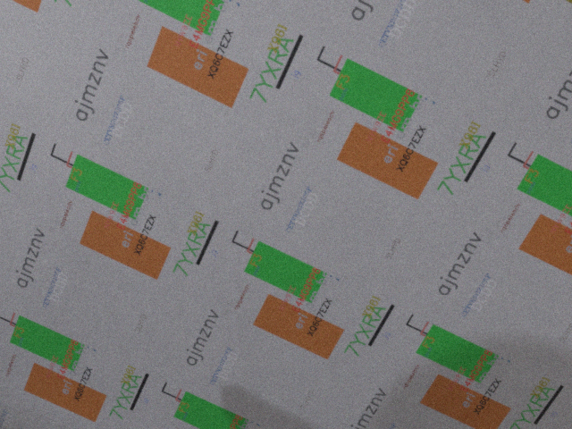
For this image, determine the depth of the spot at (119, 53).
14.5 cm
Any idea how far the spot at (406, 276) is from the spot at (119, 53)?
8.9 cm
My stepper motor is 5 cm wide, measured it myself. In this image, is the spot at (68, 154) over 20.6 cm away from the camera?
no
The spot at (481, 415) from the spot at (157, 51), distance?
12.6 cm
